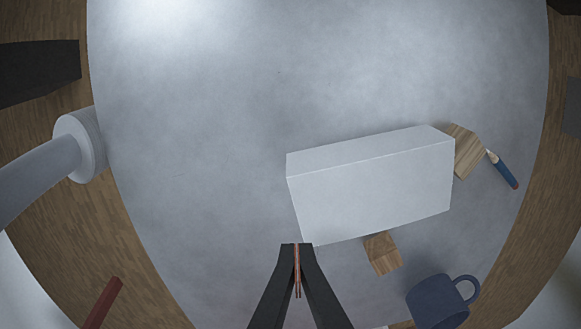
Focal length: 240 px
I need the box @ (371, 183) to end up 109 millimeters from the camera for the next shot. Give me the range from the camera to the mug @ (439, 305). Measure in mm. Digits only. 256
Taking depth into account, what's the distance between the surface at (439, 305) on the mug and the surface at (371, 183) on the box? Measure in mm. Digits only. 262
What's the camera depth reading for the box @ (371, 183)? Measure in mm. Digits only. 178
